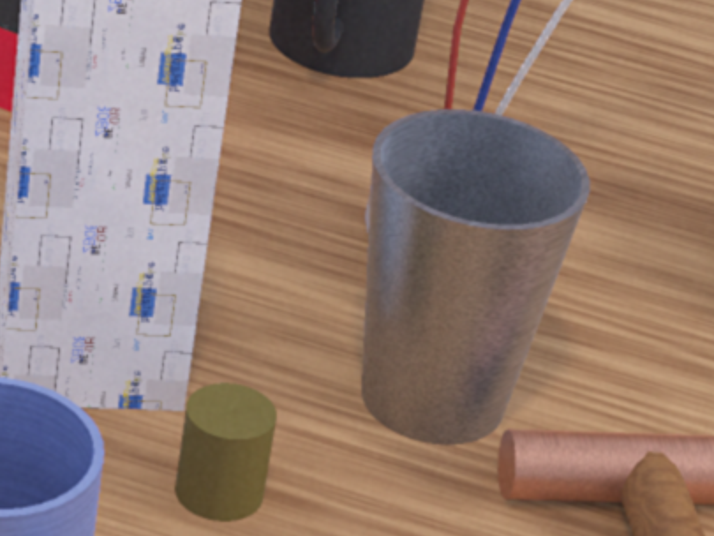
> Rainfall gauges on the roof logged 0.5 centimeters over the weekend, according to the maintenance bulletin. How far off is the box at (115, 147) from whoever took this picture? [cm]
roughly 90.4 centimeters
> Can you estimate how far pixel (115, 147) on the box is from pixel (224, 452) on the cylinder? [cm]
roughly 11.6 centimeters
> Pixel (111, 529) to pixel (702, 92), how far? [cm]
roughly 46.2 centimeters
